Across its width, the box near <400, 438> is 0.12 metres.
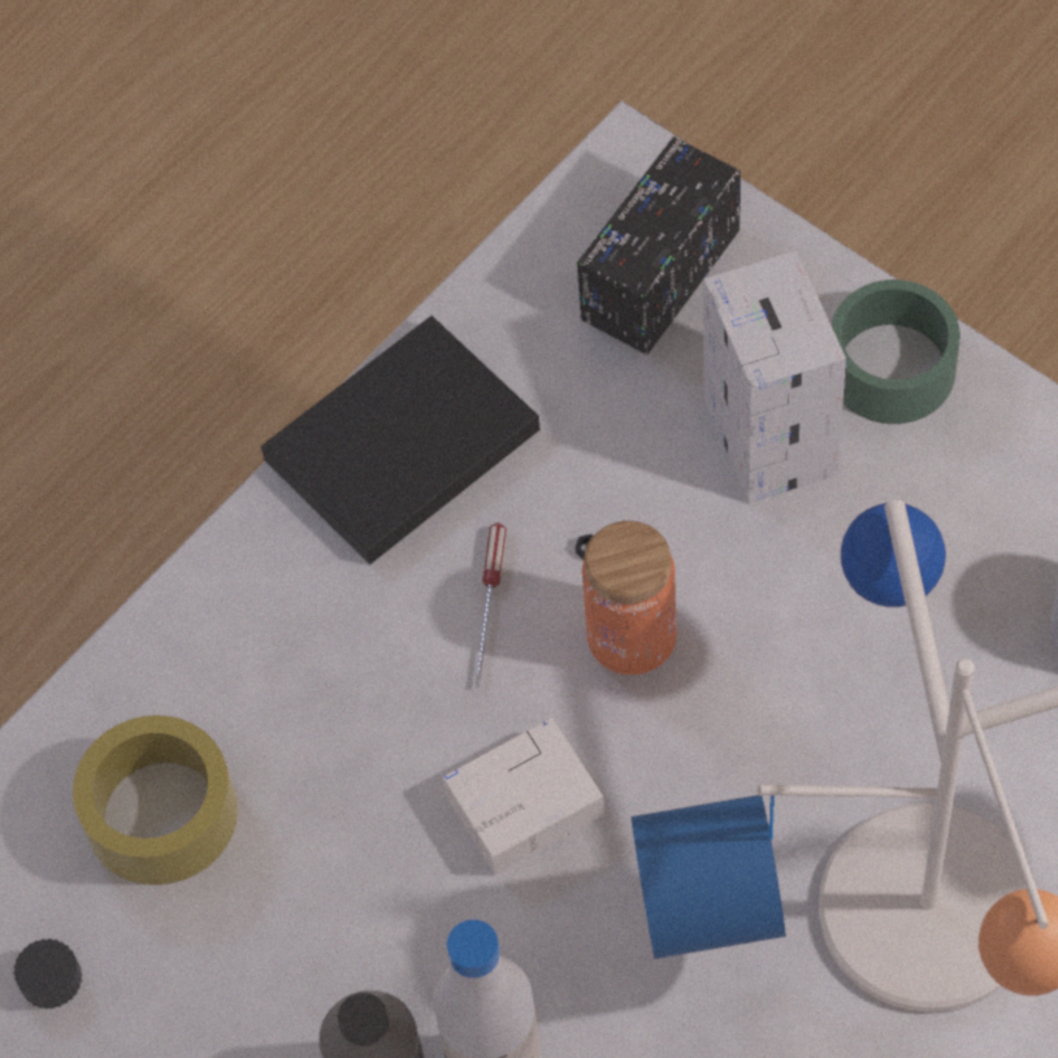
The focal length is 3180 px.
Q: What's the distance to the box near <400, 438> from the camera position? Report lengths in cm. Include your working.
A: Physical span ≈ 12.0 cm (from the question)
Edge pixels: (312, 508), (488, 368)
Span in pixels = √((488 - 312)² + (508 - 368)²) = 225 px
Depth = focal length × physical span / span in pixels = 3180 × 12.0 / 225 = 169.6 cm
